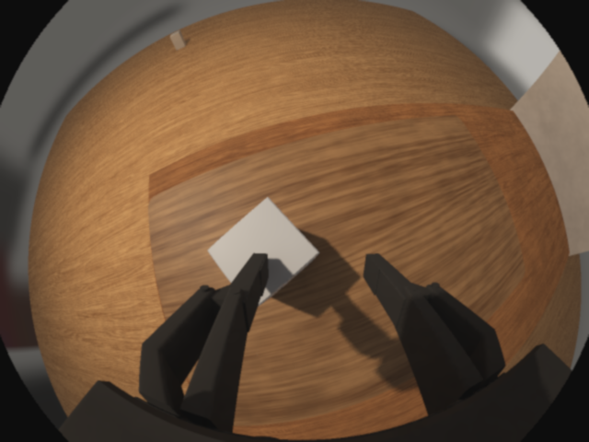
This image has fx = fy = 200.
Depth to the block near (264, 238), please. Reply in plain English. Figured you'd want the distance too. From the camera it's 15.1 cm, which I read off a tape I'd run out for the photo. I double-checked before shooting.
Depth: 15.1 cm.
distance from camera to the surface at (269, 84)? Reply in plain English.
The camera is 122 cm from the surface at (269, 84).
